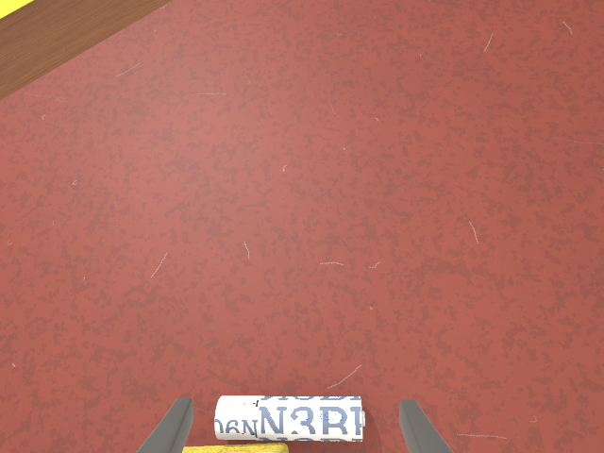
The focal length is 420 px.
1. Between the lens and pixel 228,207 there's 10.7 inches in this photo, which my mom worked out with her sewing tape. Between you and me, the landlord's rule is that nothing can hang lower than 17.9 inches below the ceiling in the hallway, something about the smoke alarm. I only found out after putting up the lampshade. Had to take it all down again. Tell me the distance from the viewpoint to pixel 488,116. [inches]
10.9
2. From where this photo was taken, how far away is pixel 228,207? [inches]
10.7
